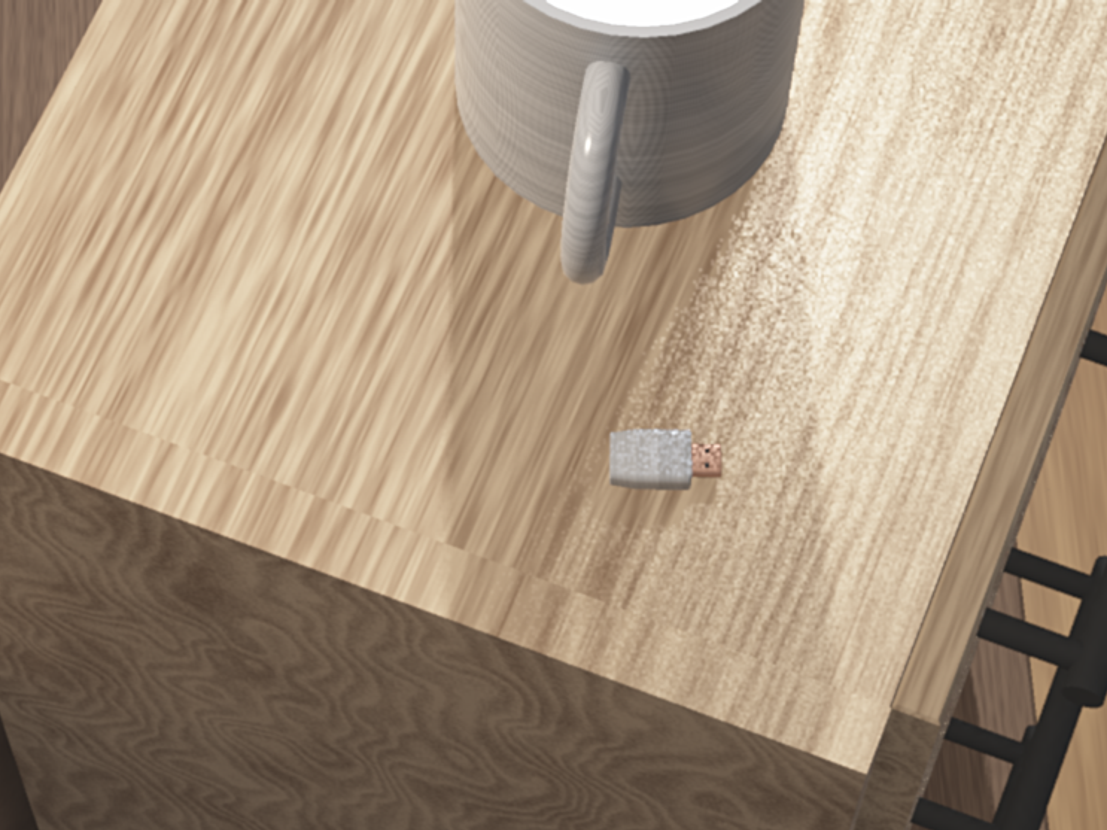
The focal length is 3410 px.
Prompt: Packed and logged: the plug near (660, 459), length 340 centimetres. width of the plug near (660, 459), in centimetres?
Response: 1.4 centimetres

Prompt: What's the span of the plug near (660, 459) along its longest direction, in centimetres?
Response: It looks closer to 2.5 centimetres, so I'd double-check that 340 centimetres.

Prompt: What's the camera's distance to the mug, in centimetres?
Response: 74.4 centimetres

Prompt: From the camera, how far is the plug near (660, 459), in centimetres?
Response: 77.9 centimetres

